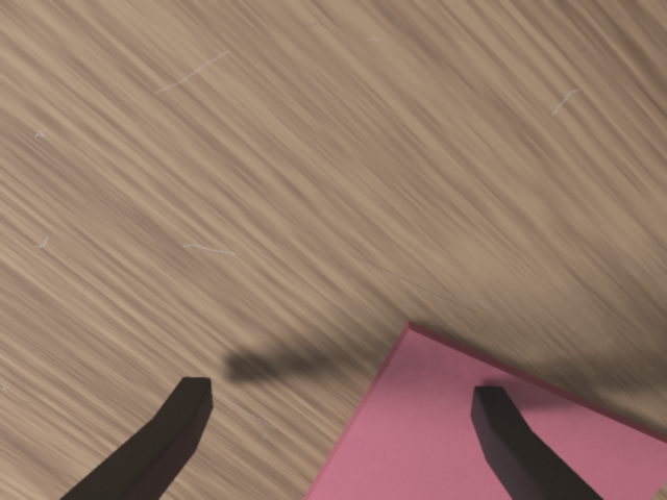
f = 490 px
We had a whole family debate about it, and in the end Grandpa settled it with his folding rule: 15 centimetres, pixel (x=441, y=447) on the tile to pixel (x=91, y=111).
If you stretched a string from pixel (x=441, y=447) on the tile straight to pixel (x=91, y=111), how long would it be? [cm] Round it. 15 centimetres
